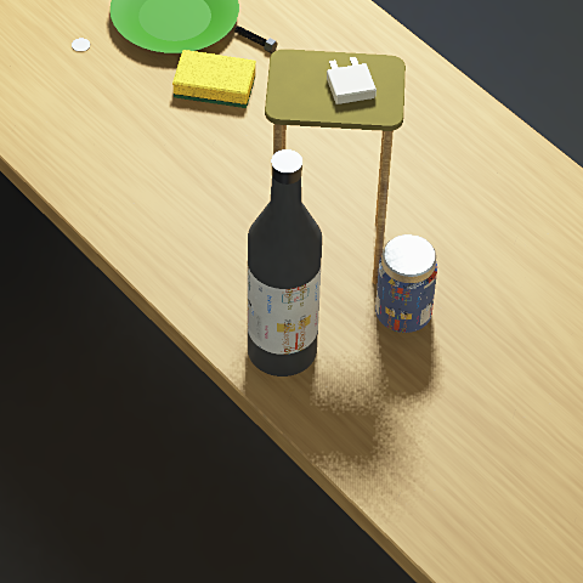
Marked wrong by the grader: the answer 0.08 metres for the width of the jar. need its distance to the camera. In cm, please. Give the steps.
True span ≈ 6.0 cm
Opposite edges: (378, 280), (434, 286)
Apparent span = sqrt((434 - 378)^2 + (286 - 280)^2) = 56 px
Focal length ≈ 1970 px
Depth = focal length * true span / apparent span = 1970 * 6.0 / 56 = 211.1 cm
